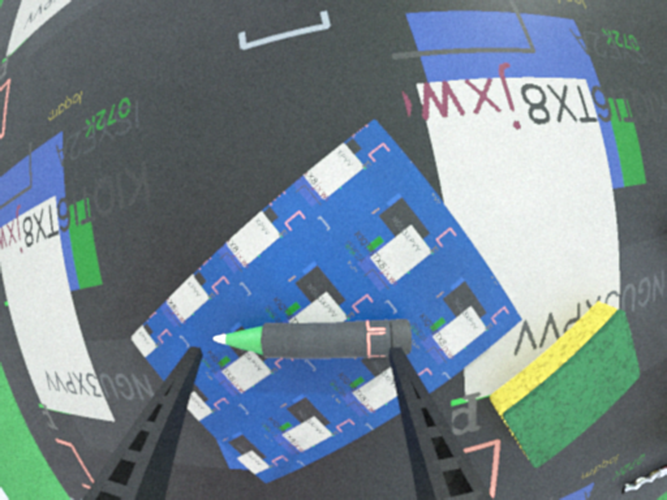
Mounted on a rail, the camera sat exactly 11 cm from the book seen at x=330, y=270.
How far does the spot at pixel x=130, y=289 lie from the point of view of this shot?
12.7 cm
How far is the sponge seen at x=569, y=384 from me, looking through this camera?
9.6 cm
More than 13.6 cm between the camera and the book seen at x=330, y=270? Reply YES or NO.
NO
